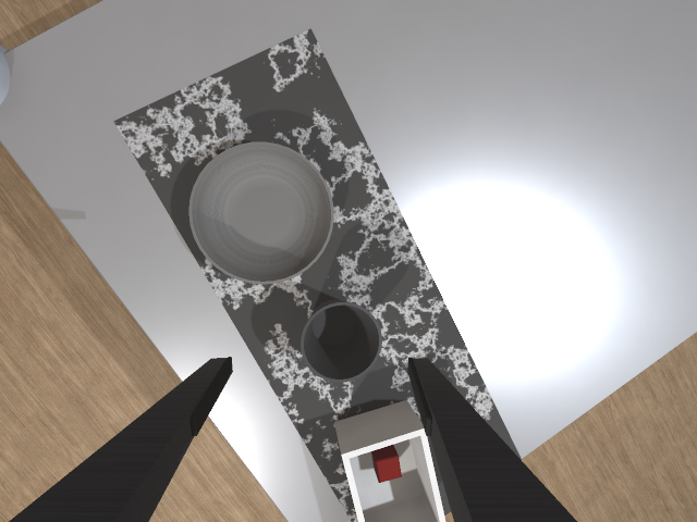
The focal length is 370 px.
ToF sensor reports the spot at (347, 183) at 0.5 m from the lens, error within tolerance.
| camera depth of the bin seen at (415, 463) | 0.55 m |
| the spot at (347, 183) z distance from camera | 0.5 m |
